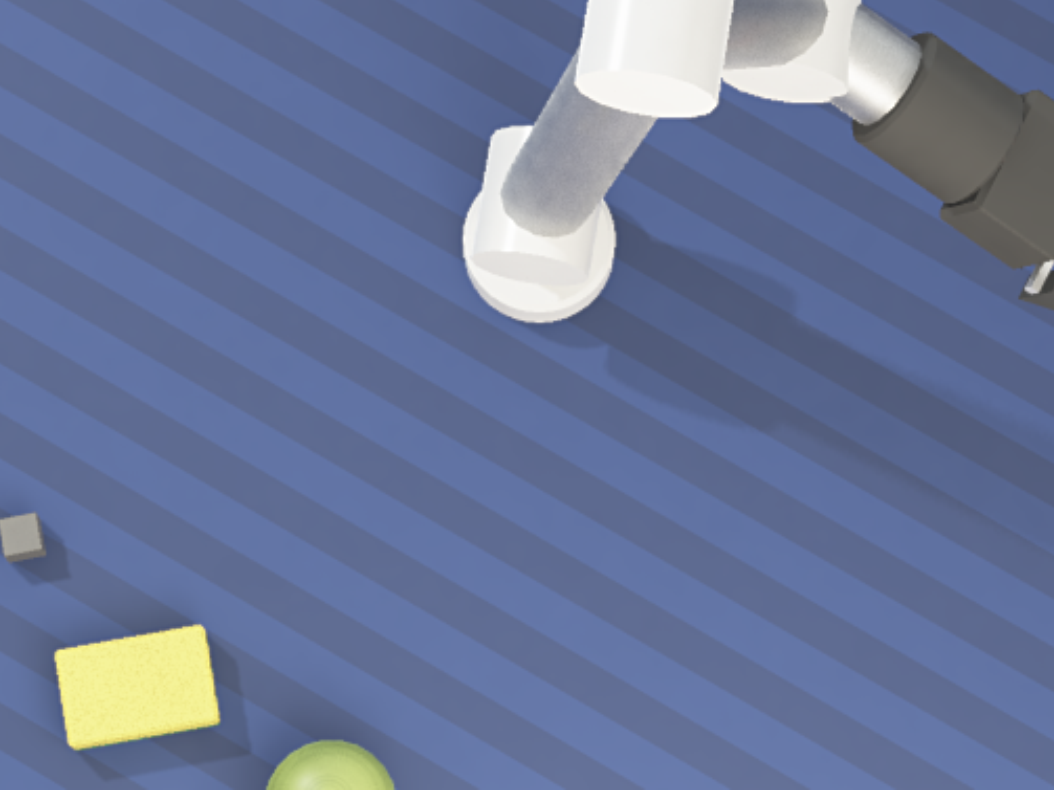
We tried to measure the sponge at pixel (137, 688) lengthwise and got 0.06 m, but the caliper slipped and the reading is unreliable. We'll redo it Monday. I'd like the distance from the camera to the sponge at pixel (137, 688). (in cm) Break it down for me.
True size: about 9.0 cm
Edges: (63, 701), (211, 674)
Apparent size = sqrt((211 - 63)^2 + (701 - 674)^2) = 150 px
Focal length: about 3750 px
Depth = focal length * true size / apparent size = 3750 * 9.0 / 150 = 225.0 cm
